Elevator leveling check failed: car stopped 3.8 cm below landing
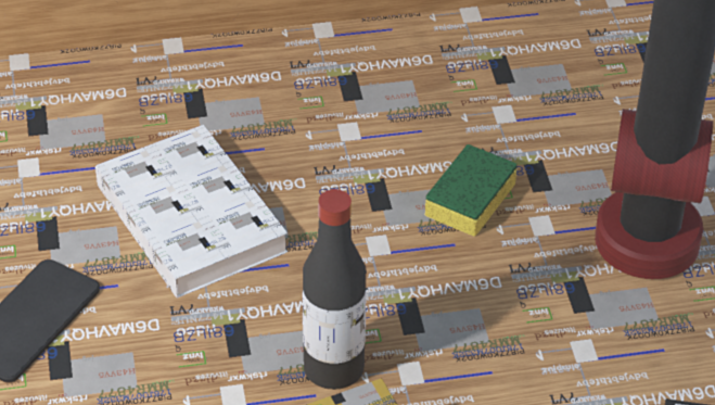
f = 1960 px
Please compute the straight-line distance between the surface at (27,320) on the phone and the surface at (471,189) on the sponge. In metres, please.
I get 0.48 m.
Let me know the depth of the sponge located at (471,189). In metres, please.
The camera is 2.07 m from the sponge located at (471,189).
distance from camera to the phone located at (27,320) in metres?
It's 1.96 m away.
